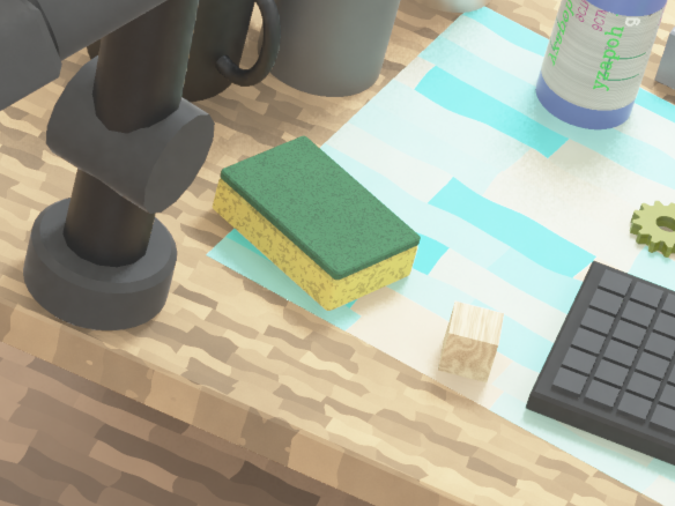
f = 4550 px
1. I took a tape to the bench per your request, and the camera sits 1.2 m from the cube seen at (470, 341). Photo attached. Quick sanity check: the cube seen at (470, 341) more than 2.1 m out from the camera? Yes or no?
no
